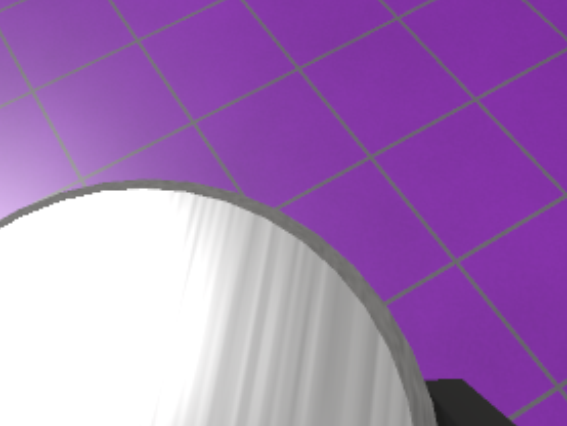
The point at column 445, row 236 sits 16 cm from the camera.
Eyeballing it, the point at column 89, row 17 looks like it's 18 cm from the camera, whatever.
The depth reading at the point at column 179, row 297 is 11.5 cm.
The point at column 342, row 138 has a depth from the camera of 16.9 cm.
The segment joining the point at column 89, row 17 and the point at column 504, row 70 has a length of 9.7 cm.
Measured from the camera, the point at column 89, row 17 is 18.4 cm away.
